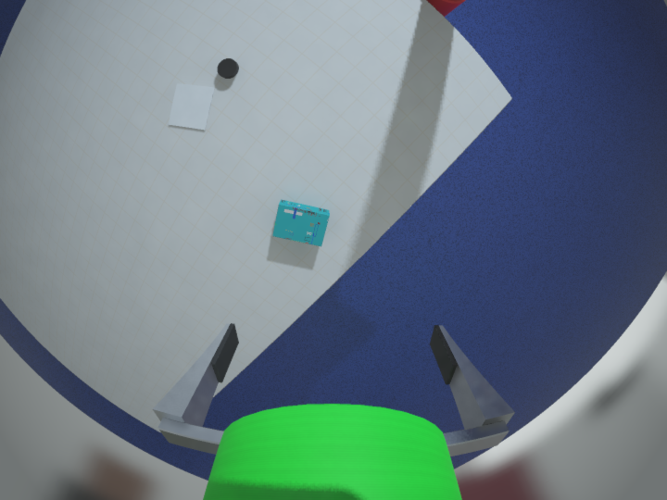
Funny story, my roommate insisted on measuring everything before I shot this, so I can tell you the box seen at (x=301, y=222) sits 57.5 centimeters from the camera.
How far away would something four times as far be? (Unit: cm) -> 230 centimeters.
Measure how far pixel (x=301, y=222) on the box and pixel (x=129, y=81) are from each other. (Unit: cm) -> Roughly 55.4 centimeters.
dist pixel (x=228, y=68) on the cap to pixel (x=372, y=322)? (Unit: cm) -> Roughly 214.9 centimeters.
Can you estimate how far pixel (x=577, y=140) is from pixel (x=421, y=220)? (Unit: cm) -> Roughly 177.1 centimeters.
